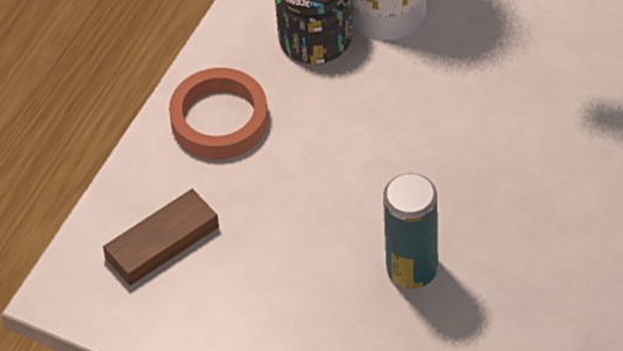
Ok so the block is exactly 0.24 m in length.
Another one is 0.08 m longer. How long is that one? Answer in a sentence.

It works out to 0.32 m.

